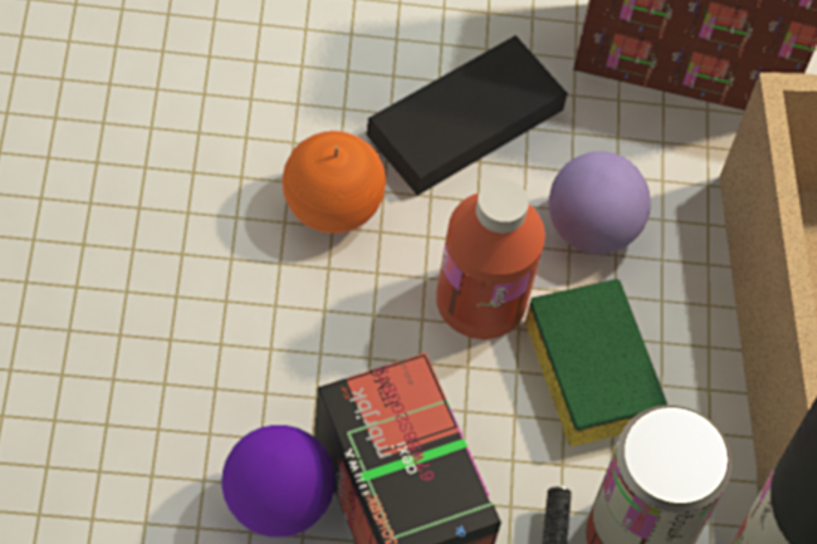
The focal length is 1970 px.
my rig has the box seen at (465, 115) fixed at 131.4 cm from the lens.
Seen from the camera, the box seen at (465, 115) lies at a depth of 131.4 cm.
